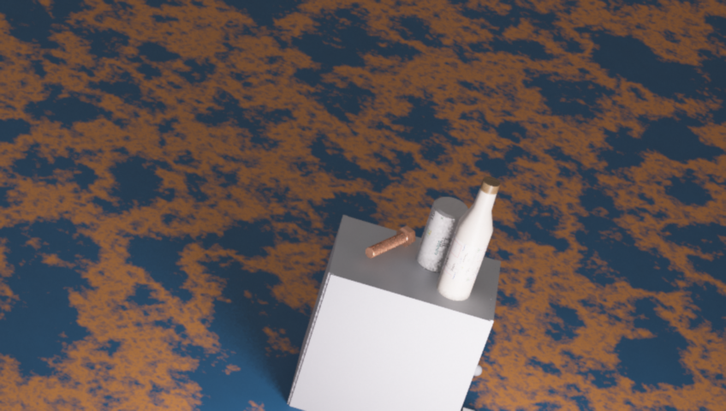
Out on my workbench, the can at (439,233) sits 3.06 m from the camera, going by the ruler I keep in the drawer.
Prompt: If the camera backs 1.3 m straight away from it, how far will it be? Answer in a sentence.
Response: Going by the figure you gave, it's 4.36 m.

